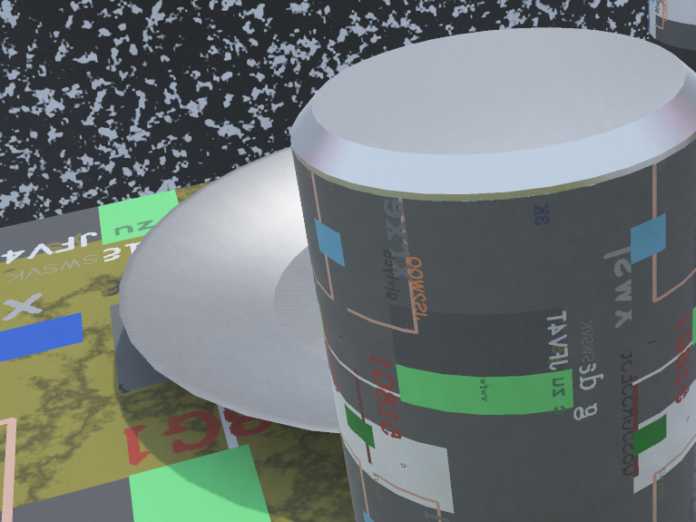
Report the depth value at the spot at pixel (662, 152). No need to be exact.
6 inches
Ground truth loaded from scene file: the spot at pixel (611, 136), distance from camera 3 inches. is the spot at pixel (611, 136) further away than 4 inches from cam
no
